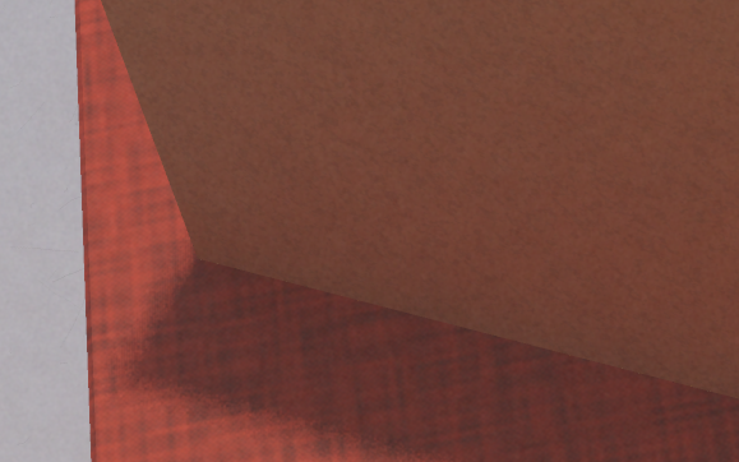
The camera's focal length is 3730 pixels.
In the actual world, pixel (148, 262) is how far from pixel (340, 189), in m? 0.085
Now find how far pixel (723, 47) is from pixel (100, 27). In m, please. 0.29
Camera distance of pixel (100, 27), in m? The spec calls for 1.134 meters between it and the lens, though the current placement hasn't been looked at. 1.086
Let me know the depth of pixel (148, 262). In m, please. 1.025
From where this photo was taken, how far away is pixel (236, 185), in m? 0.984
